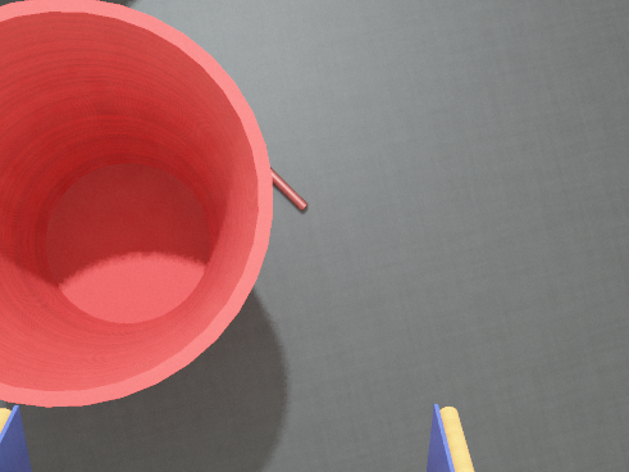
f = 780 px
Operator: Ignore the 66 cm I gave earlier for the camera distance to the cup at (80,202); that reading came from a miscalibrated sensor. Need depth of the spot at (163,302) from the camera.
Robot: Relative to the camera, the spot at (163,302) sits at a depth of 25 cm.
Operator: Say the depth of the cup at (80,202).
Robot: The cup at (80,202) sits 25.1 cm from the camera.
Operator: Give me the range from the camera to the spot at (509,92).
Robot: The camera is separated from the spot at (509,92) by 27.5 cm.
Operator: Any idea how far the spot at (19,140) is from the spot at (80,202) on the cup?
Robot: In the real scene, the spot at (80,202) on the cup and the spot at (19,140) are separated by 4.7 cm, point to point.
